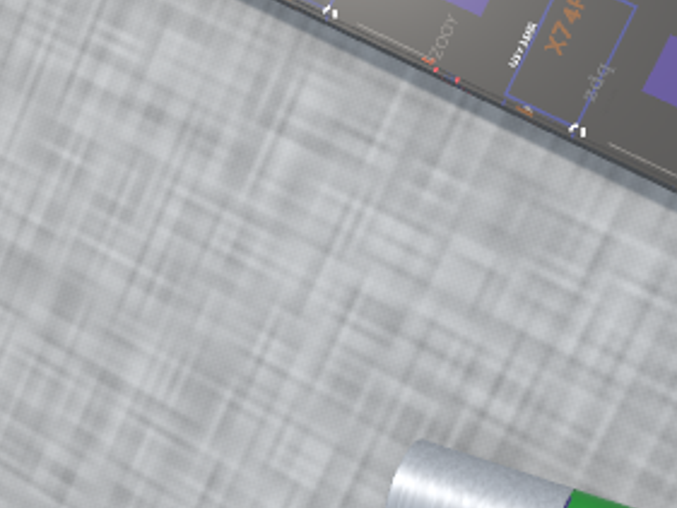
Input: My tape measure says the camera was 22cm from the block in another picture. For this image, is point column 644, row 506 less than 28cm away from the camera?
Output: Yes
